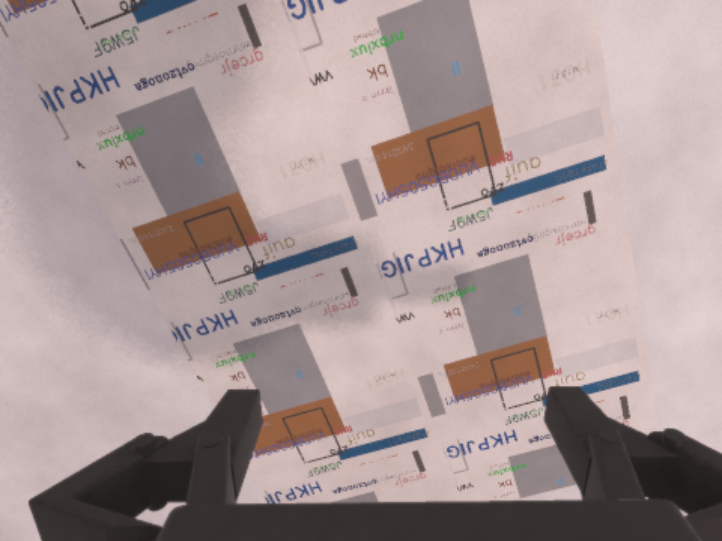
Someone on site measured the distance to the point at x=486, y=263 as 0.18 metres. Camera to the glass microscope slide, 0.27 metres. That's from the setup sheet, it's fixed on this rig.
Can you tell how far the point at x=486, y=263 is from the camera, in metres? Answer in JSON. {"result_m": 0.18}
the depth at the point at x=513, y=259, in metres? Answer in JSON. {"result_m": 0.18}
